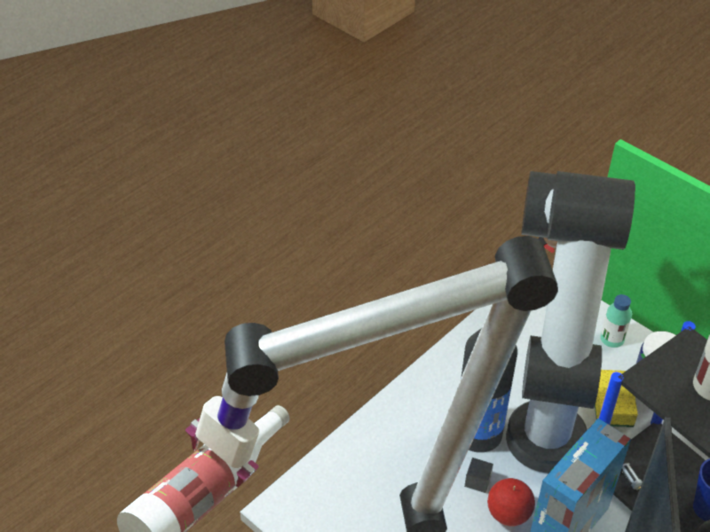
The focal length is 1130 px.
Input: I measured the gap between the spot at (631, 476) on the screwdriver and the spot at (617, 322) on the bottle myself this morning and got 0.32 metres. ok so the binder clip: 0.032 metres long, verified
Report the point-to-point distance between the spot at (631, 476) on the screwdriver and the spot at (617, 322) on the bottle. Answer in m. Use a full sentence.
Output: A straight line from the spot at (631, 476) on the screwdriver to the spot at (617, 322) on the bottle would be 0.32 metres long.
